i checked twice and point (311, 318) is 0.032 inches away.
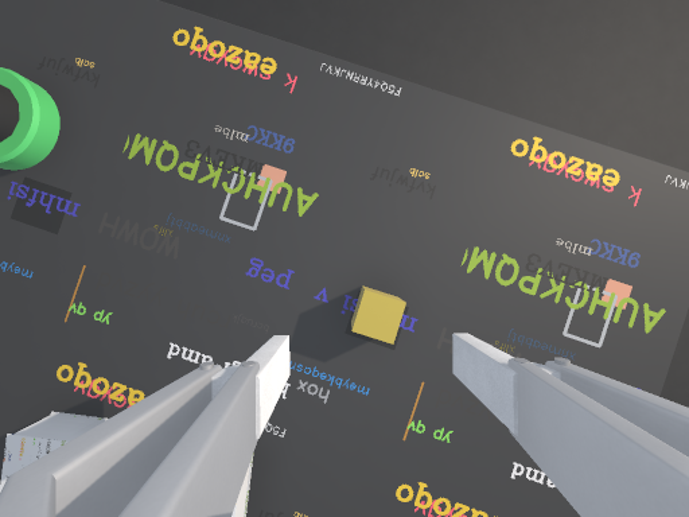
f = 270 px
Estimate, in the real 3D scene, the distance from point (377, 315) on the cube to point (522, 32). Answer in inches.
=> approximately 52 inches
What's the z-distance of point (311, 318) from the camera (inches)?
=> It looks closer to 10 inches, so I'd double-check that 0.032 inches.
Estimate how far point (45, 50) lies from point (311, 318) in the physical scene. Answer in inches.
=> approximately 14.6 inches
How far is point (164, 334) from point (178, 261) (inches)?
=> approximately 2.8 inches
